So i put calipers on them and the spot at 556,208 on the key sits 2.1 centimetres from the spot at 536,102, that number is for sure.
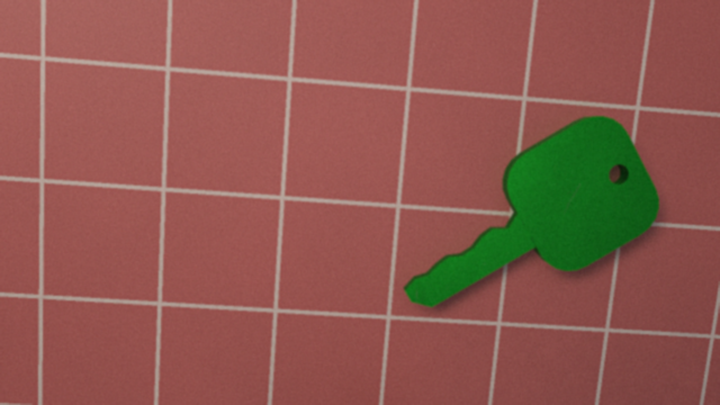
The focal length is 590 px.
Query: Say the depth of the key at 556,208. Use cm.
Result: 11.4 centimetres from the camera.
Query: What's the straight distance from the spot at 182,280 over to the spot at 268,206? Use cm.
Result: I get 2.2 centimetres.
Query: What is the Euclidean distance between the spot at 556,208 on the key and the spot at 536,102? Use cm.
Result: I get 2.1 centimetres.
